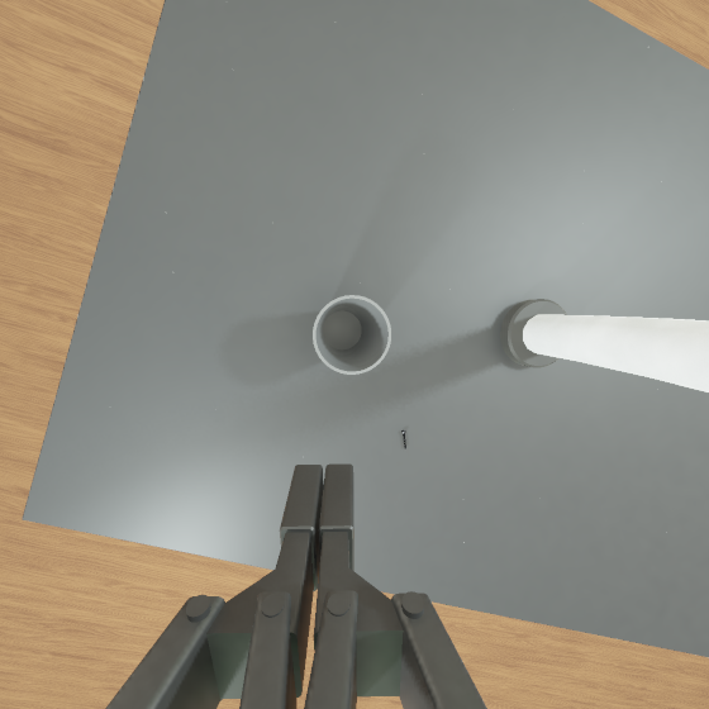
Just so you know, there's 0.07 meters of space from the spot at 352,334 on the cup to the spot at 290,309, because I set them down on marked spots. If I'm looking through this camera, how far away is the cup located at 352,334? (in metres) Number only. 0.37
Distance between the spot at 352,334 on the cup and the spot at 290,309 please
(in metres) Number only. 0.07
